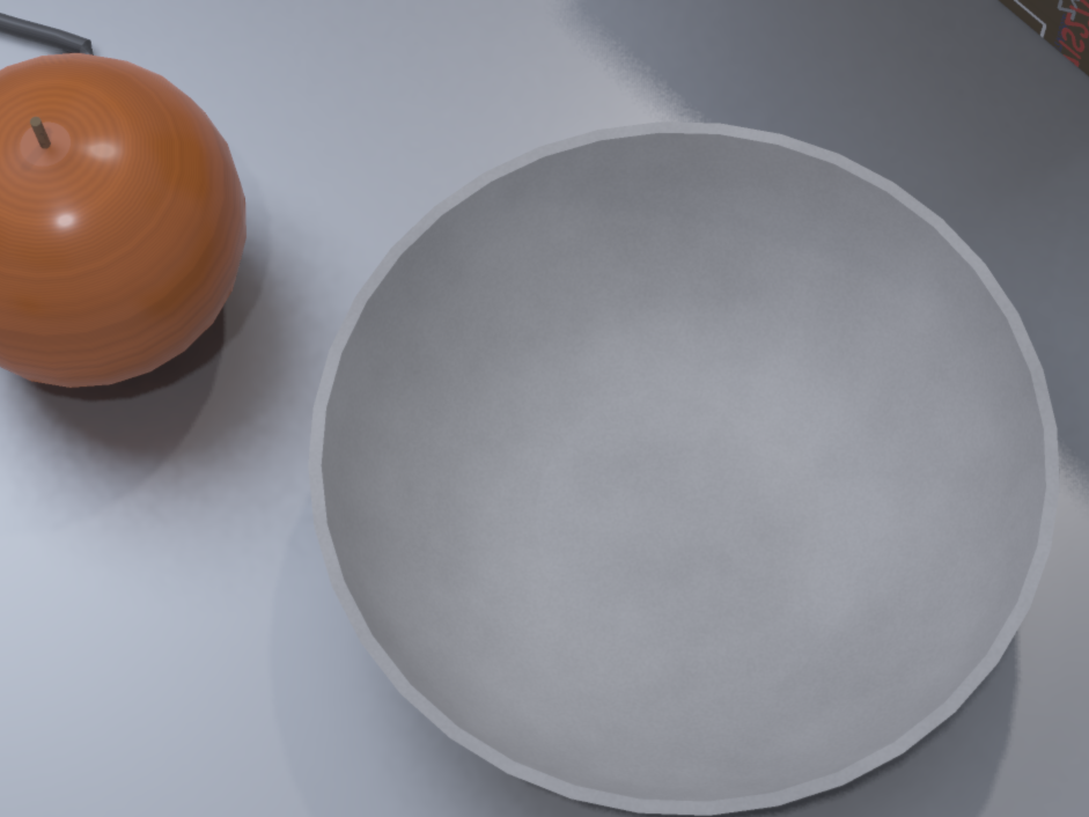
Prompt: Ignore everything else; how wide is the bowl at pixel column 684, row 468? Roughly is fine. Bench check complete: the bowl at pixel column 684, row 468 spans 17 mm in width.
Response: Roughly 17 cm. The 17 mm figure must have the wrong number or unit.

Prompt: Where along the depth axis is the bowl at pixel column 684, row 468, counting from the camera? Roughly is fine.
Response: 59 cm.

